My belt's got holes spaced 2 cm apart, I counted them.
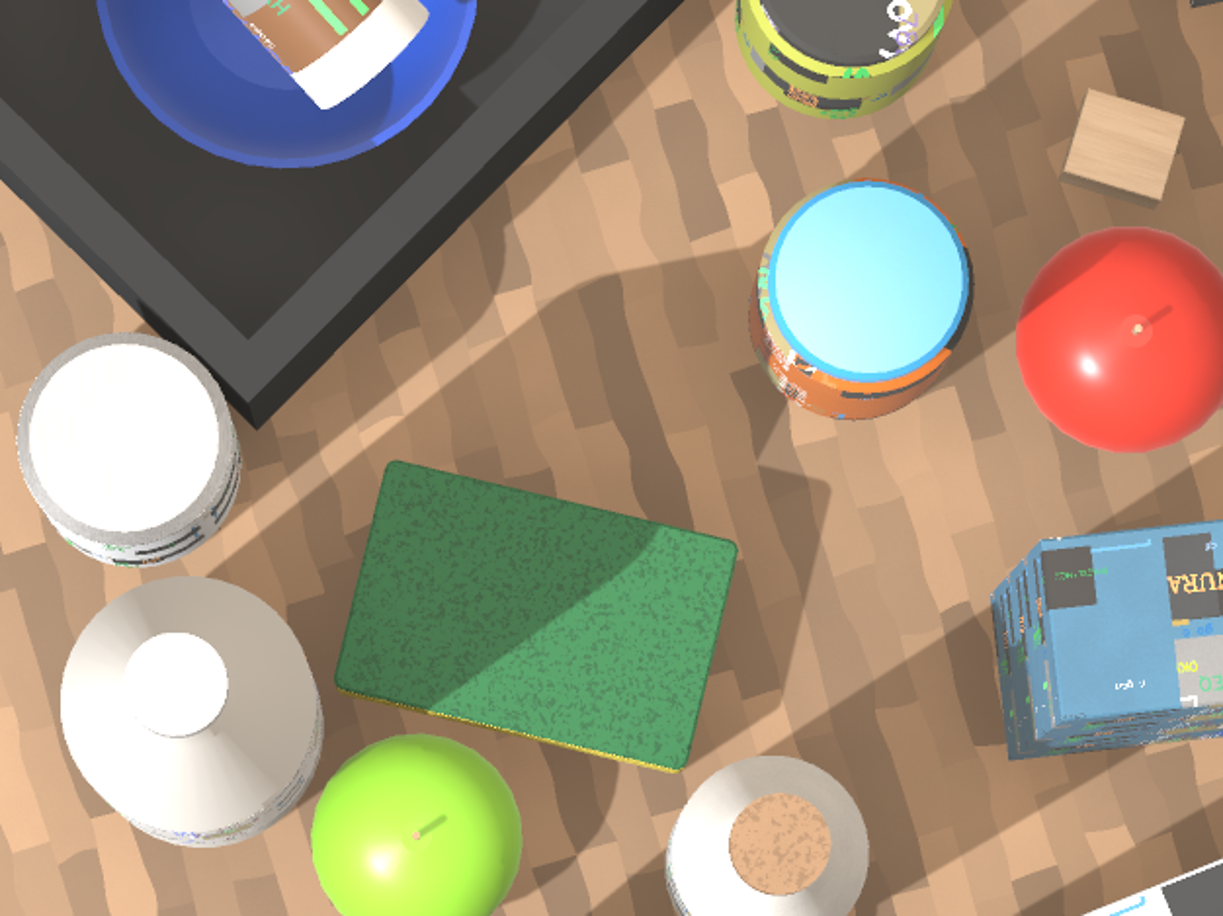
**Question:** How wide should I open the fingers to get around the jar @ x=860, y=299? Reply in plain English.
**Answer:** It measures about 6 cm.

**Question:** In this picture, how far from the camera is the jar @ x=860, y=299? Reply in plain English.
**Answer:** Roughly 304 cm from the viewpoint.

